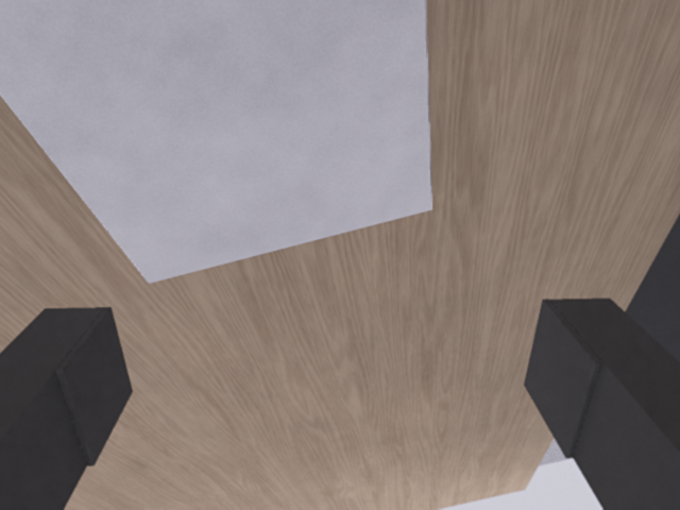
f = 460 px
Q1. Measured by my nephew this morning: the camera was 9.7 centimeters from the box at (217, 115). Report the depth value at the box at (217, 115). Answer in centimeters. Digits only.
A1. 9.7

